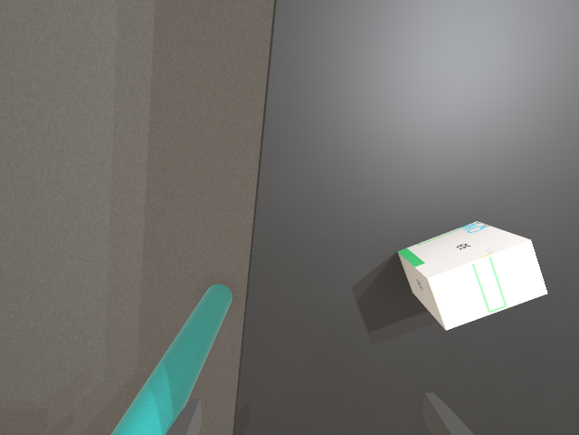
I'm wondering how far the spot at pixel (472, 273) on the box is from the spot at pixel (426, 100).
Just about 147mm.

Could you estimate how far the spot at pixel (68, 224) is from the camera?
I'd estimate 1221mm.

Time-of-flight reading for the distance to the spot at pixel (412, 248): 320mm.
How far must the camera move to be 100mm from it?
It works out to 220mm.

